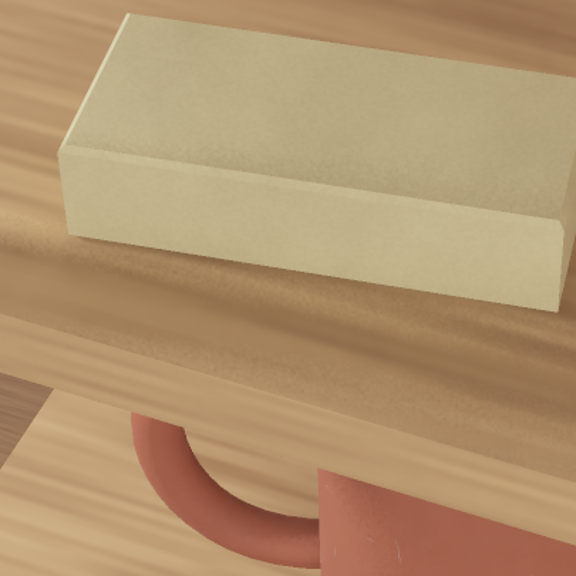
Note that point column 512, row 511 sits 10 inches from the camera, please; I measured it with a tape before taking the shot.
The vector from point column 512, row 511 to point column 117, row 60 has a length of 3 inches.
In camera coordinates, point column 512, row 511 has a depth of 10 inches.
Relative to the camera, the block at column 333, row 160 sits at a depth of 10 inches.
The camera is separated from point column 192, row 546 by 15 inches.
